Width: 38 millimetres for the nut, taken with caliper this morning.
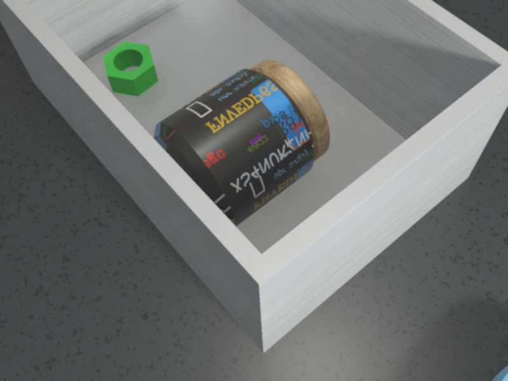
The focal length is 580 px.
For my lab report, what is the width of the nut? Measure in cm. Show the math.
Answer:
True span = 3.8 cm (your figure)
No estimate is needed, so the answer is 3.8 cm.
